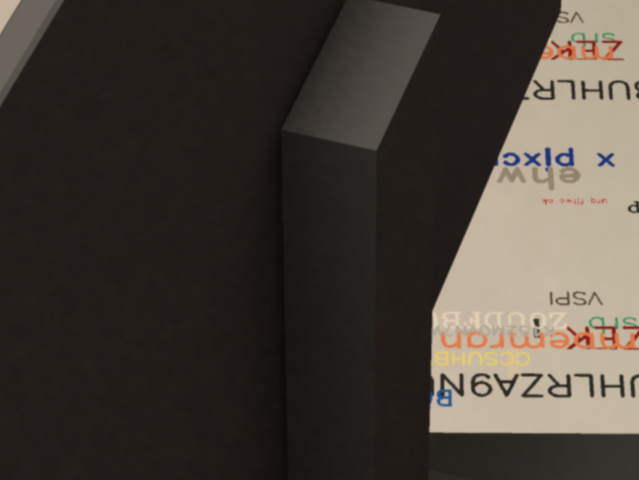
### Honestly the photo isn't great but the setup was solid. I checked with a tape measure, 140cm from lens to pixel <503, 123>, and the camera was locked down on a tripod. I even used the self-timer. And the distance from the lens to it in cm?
140cm

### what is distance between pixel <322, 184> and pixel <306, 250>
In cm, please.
about 3.2cm

